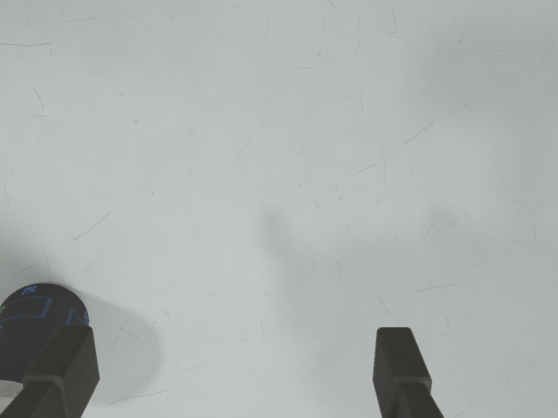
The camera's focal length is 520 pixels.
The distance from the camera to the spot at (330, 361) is 15.2 inches.
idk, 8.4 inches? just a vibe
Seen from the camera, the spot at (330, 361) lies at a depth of 15.2 inches.
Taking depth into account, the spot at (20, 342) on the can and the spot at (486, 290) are 13.1 inches apart.
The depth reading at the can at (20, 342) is 9.3 inches.
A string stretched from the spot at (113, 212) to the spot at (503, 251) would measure 11.6 inches.
